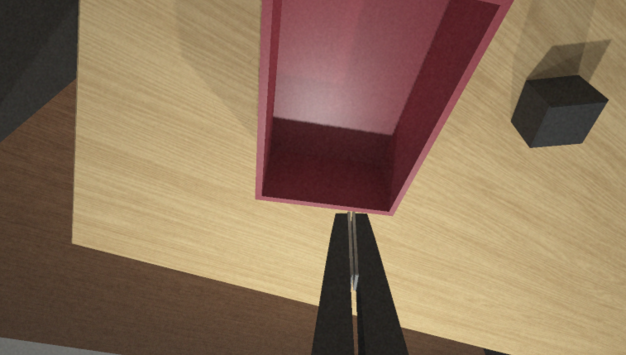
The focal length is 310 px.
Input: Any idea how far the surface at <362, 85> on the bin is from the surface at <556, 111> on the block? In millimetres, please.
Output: 146
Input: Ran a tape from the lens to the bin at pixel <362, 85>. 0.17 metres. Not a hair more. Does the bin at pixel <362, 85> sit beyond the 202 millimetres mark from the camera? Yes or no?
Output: No.
